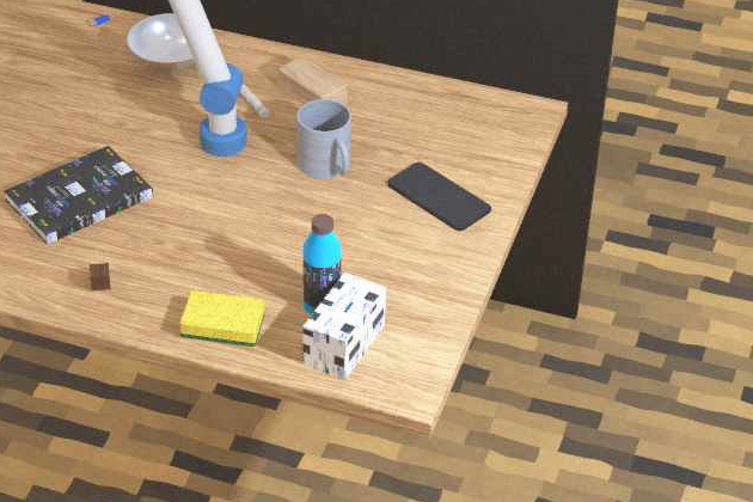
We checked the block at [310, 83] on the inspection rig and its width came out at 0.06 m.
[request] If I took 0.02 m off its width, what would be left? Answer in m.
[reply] 0.04 m.
